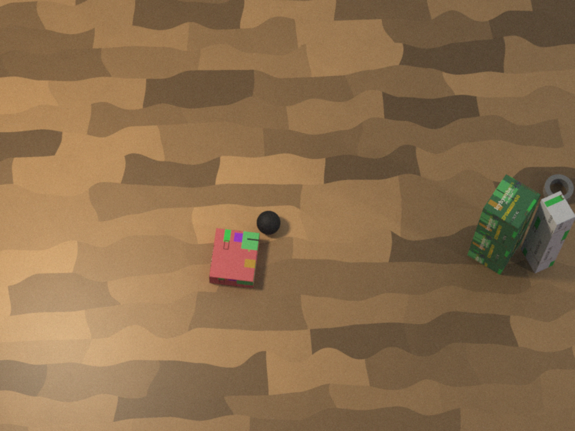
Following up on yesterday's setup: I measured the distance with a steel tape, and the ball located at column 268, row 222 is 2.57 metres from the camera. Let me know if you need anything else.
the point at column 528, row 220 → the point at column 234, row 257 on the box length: 0.48 metres
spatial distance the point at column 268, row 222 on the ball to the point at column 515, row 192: 0.41 metres
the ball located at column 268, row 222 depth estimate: 2.57 metres
